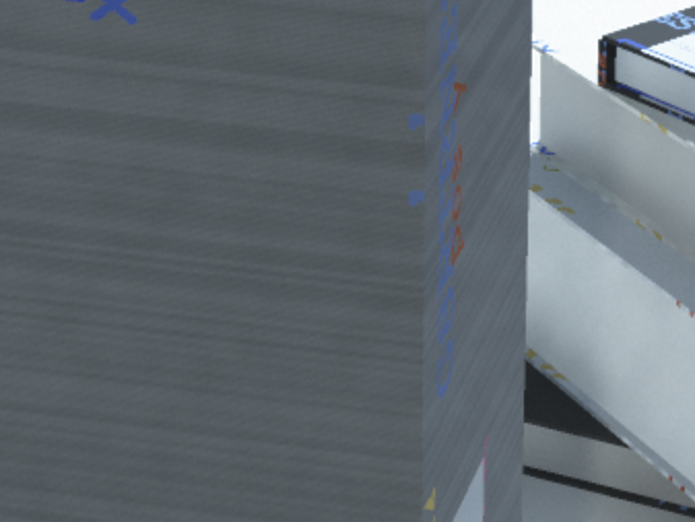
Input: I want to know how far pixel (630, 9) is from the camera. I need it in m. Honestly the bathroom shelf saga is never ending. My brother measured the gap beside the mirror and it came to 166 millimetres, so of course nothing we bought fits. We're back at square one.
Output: 0.788
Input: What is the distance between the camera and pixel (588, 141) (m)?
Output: 0.58
